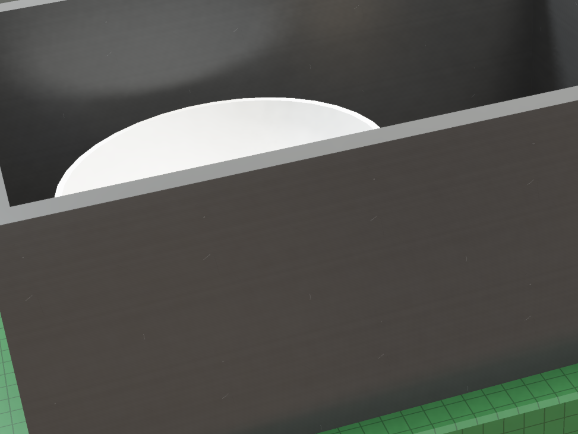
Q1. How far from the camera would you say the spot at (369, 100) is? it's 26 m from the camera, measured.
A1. 26 m can't be right. It looks like about 25.8 inches.

